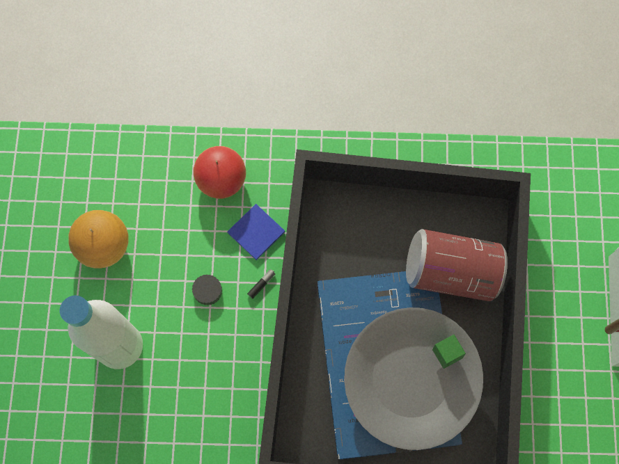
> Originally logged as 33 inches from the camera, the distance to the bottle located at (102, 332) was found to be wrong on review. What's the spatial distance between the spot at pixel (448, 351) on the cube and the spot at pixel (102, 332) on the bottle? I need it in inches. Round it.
16 inches
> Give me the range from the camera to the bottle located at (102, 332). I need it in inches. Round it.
40 inches
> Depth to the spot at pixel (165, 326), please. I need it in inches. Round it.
47 inches
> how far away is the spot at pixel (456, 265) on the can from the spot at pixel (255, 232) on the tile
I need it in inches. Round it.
11 inches
